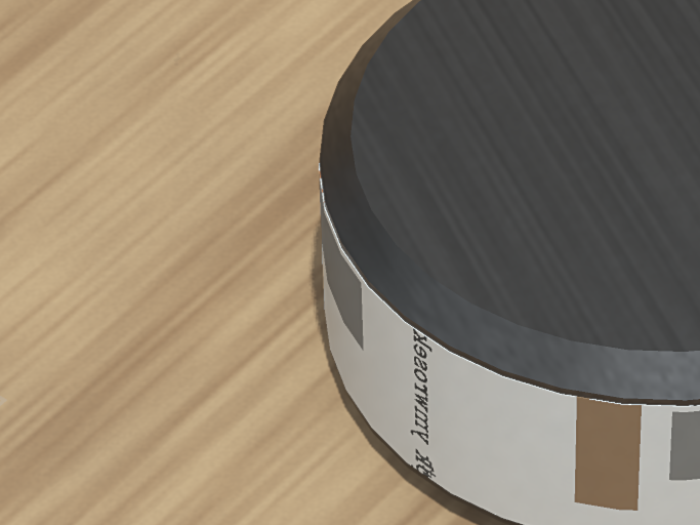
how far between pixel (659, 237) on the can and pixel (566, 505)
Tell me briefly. About 3.4 cm.
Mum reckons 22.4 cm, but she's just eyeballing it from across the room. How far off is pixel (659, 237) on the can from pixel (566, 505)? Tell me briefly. roughly 3.4 cm
